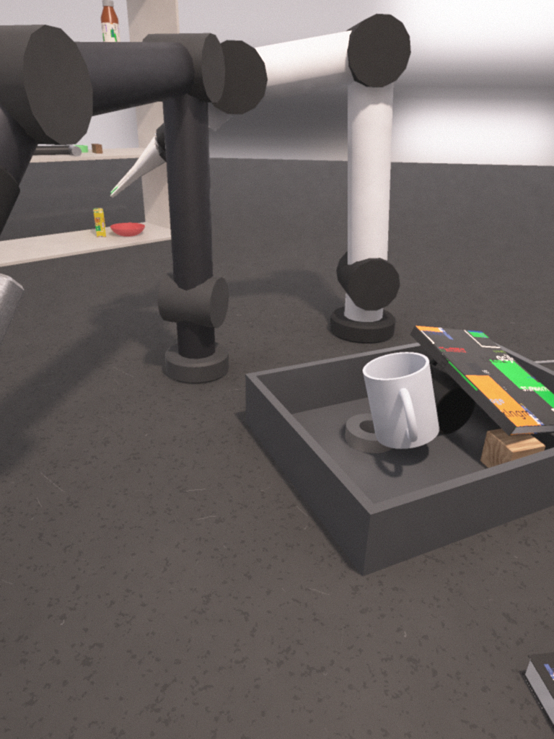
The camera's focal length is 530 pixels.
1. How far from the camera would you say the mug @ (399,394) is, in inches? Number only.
24
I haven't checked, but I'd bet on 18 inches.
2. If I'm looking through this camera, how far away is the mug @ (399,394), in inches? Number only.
24
